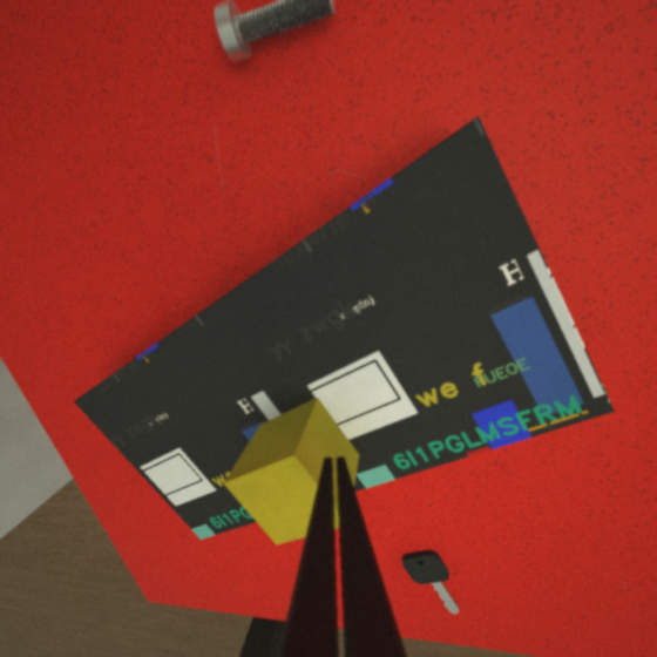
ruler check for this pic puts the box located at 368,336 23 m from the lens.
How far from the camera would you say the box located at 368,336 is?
It looks closer to 0.115 m, so I'd double-check that 23 m.
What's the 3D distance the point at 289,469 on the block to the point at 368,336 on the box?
0.054 m
